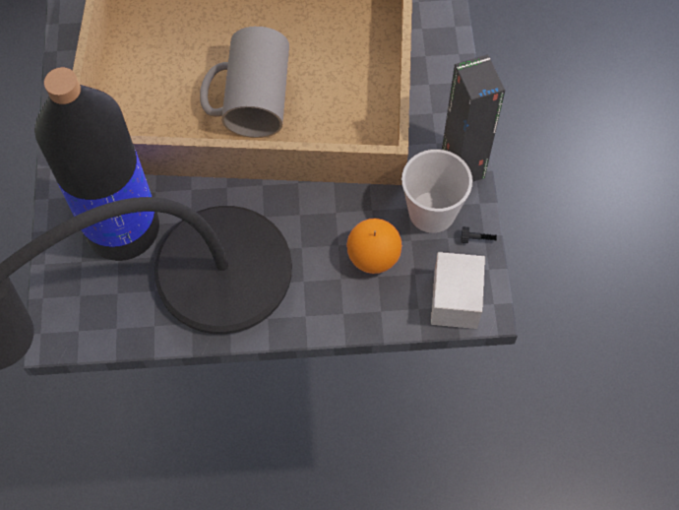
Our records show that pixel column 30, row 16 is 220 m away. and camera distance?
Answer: About 220.2 centimeters, going by the photo. Is 220 m a typo?
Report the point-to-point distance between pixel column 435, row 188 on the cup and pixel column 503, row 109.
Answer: 85.1 centimeters
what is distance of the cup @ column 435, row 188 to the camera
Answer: 129.9 centimeters
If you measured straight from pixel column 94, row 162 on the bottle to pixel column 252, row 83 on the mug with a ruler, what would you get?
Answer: 27.8 centimeters
